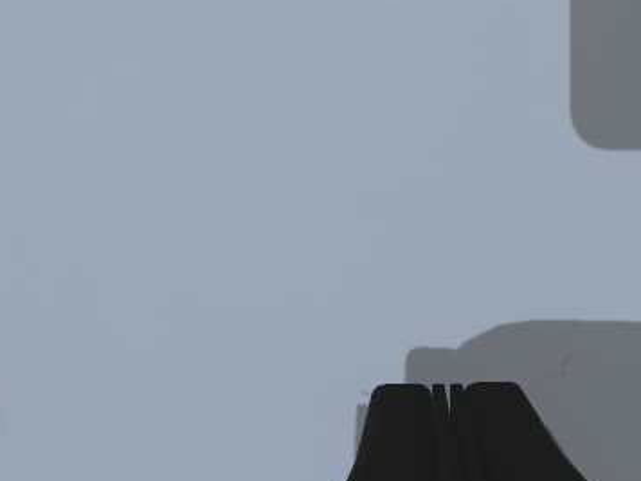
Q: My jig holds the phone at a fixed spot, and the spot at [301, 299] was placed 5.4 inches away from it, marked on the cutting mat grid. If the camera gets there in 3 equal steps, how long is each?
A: 1.8 inches
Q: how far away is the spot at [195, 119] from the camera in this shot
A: approx. 5.5 inches
